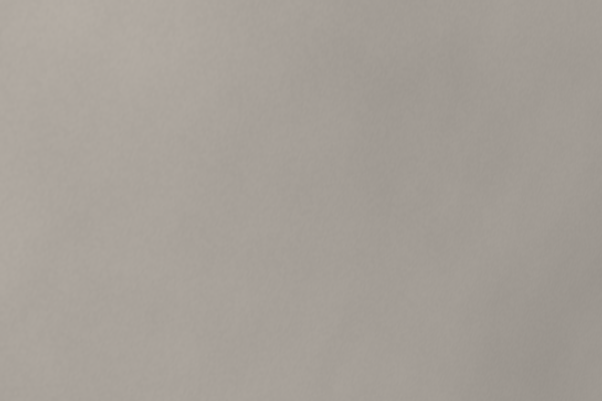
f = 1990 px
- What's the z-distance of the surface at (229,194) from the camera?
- 279 mm
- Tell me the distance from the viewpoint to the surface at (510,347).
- 343 mm
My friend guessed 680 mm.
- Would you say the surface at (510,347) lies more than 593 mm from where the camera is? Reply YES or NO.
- NO
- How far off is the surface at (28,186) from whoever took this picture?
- 251 mm
